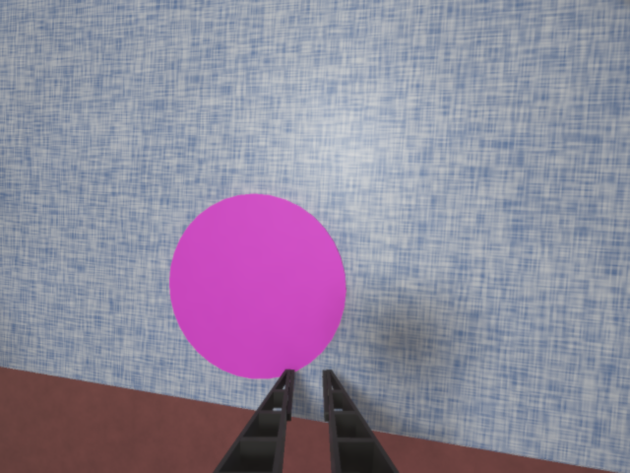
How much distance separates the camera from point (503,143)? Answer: About 14.5 cm
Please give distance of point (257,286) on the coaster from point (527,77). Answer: About 17 cm
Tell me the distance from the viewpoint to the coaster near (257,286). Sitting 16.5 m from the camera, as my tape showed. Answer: That 16.5 m doesn't fit this picture. I'd estimate 16.5 cm.
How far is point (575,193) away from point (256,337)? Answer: About 17.5 cm
